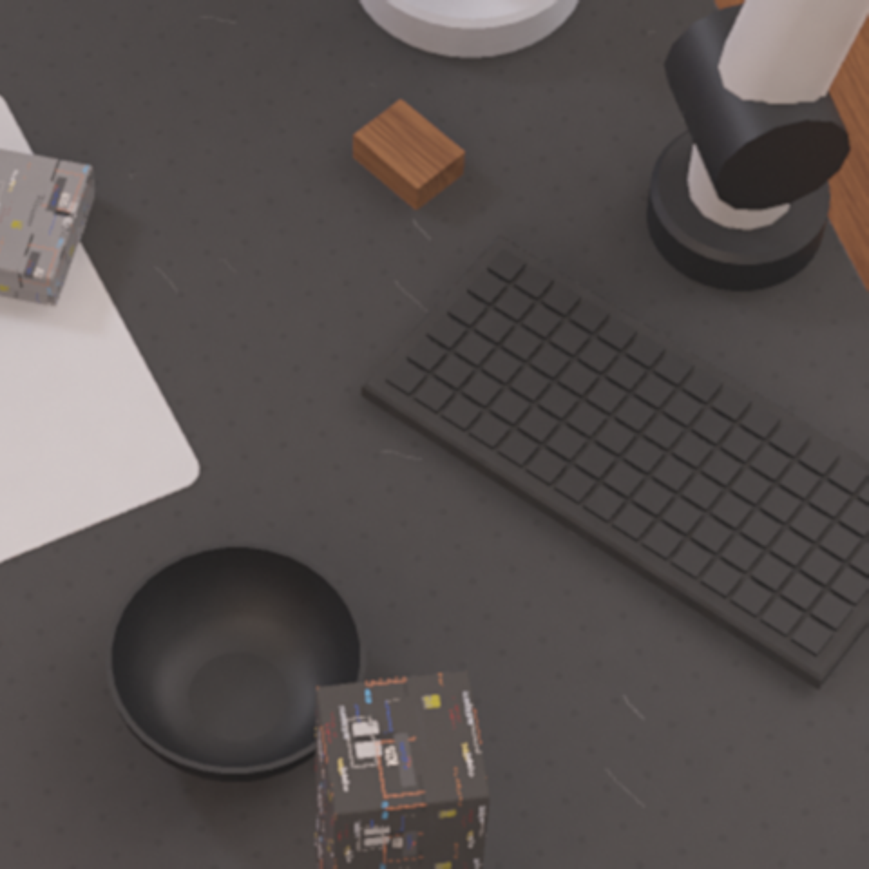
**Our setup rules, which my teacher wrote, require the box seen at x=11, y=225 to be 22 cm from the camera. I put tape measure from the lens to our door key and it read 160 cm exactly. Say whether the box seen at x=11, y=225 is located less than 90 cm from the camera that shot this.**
No

